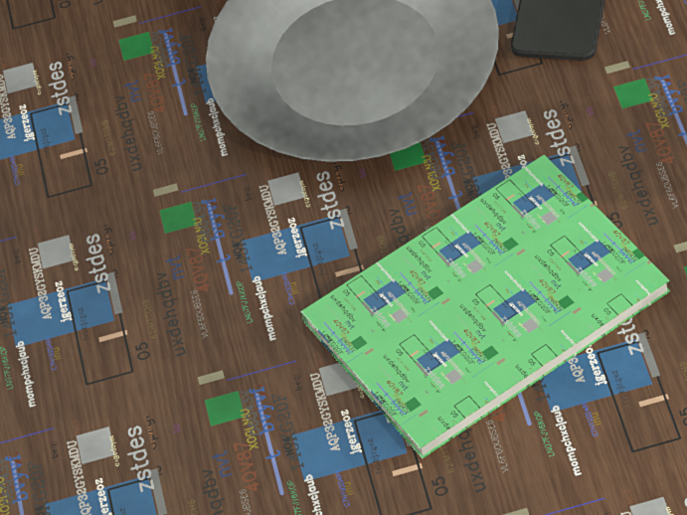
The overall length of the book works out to 0.25 m.
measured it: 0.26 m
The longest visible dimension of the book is 0.26 m.
